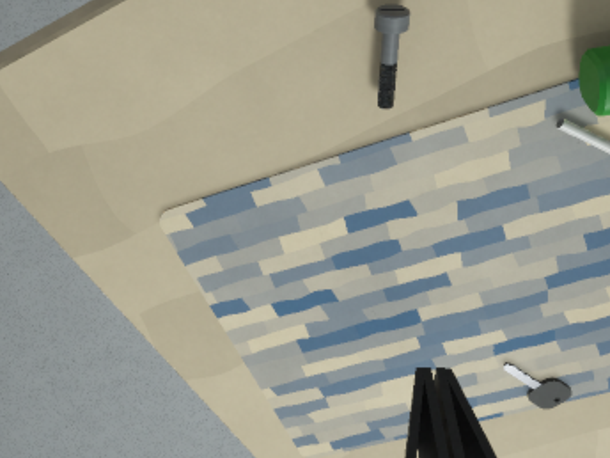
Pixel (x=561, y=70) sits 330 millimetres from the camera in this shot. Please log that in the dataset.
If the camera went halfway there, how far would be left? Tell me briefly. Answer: Going by the figure you gave, it's 165 millimetres.
